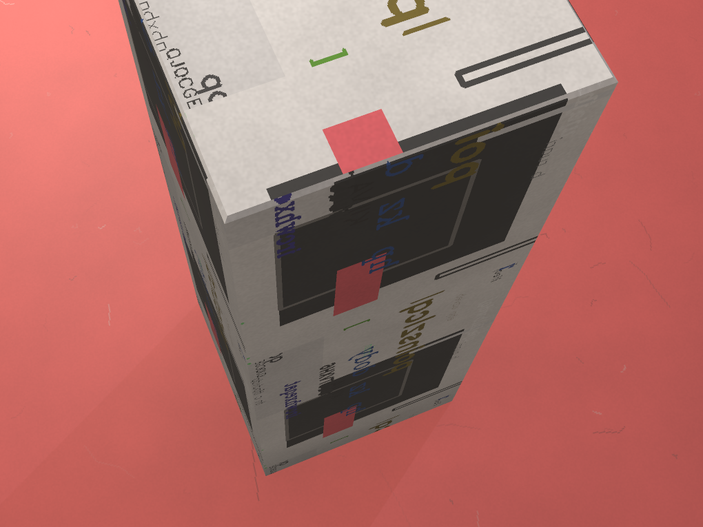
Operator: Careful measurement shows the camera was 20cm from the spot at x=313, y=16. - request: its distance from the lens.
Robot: 20cm
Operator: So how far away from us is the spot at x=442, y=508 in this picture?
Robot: 39.8cm
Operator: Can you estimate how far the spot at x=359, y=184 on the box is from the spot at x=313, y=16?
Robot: 3.5cm
